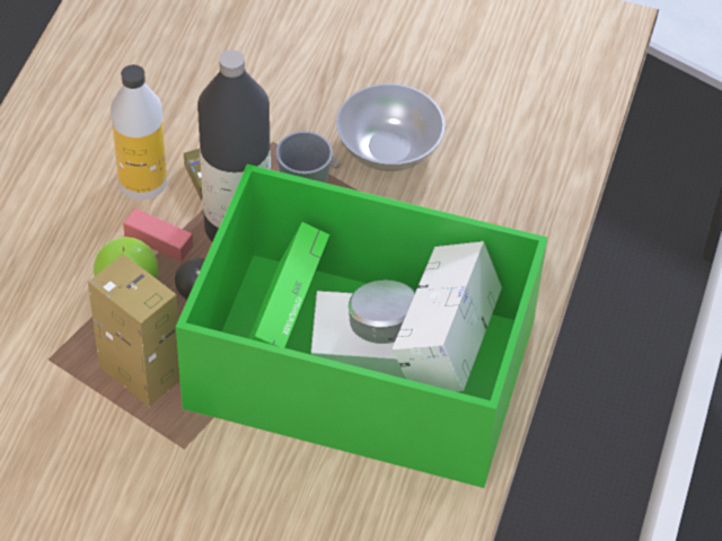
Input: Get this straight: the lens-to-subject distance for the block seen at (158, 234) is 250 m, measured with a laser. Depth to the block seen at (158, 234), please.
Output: That 250 m doesn't fit this picture. I'd estimate 250cm.
